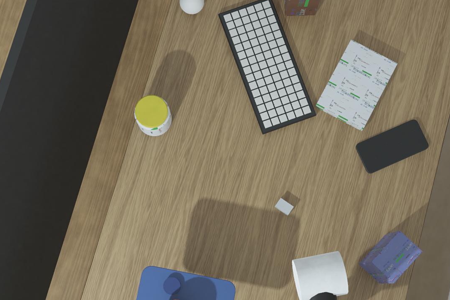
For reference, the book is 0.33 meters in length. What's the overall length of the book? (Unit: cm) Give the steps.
True span = 33.0 cm (your figure)
No estimate is needed, so the answer is 33.0 cm.
